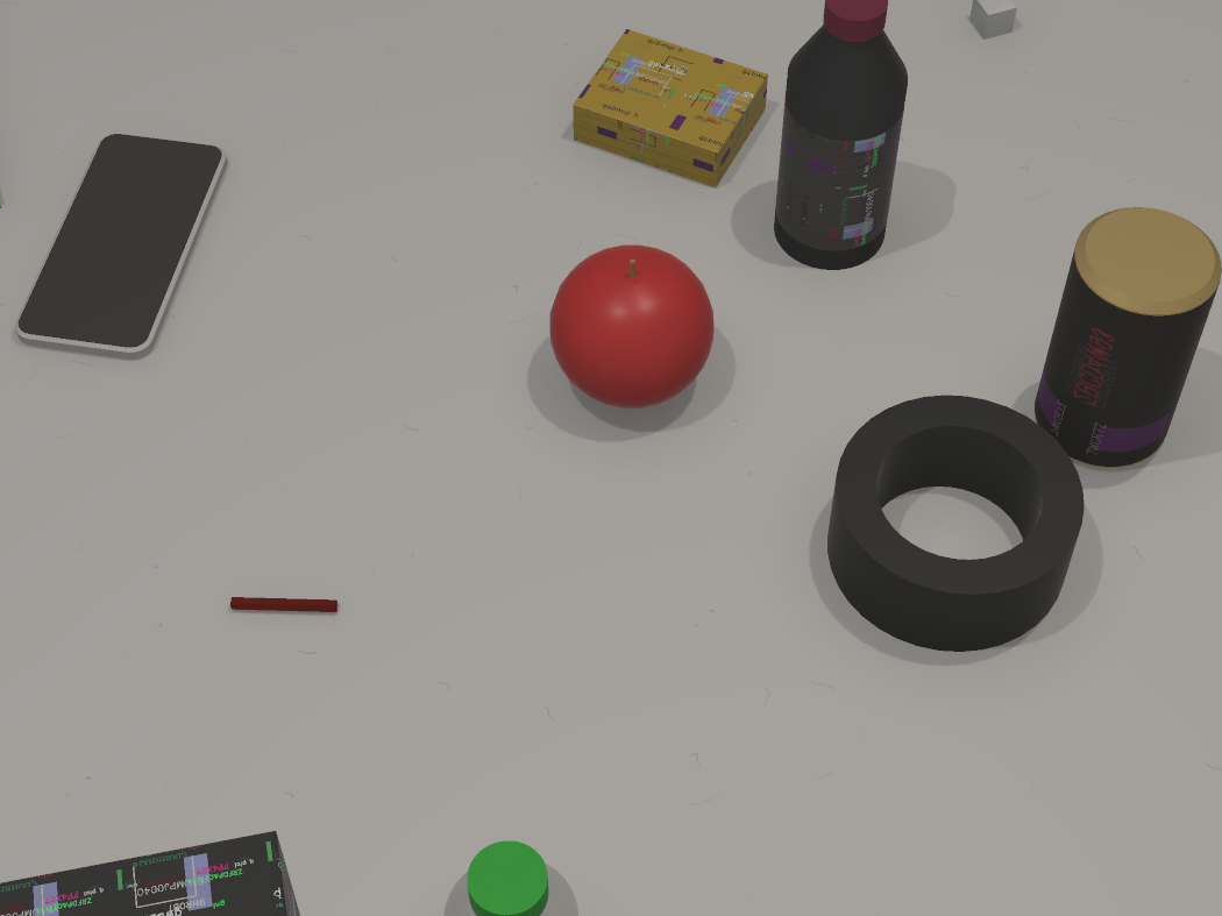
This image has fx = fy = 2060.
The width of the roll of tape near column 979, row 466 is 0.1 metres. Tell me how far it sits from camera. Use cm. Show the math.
Real size ≈ 10.0 cm (as stated)
Endpoints: (832, 500), (1075, 546)
Size in pixels = √((1075 − 832)² + (546 − 500)²) = 247 px
Distance = focal length × real size ÷ size in pixels = 2060 × 10.0 ÷ 247 = 83.4 cm
